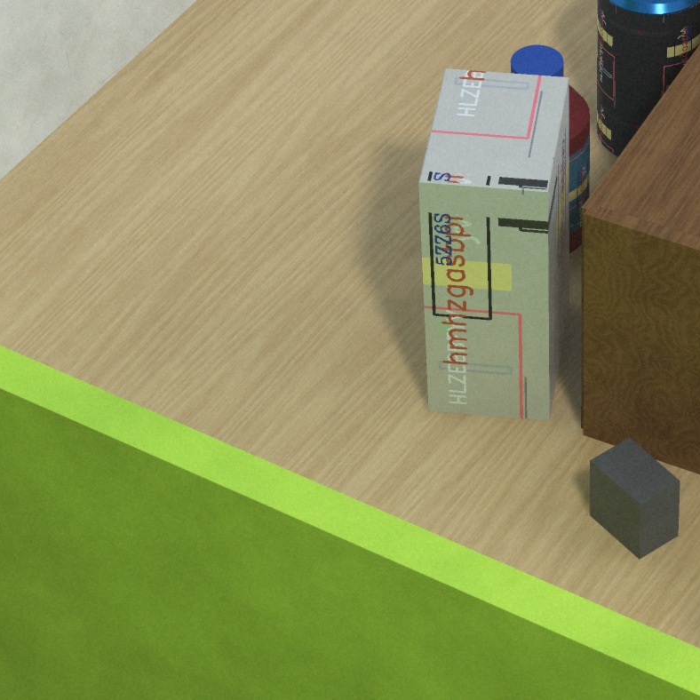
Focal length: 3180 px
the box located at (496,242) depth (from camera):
1.68 m
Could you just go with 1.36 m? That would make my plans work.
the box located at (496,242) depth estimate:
1.68 m
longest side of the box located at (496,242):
0.19 m
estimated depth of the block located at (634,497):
1.67 m
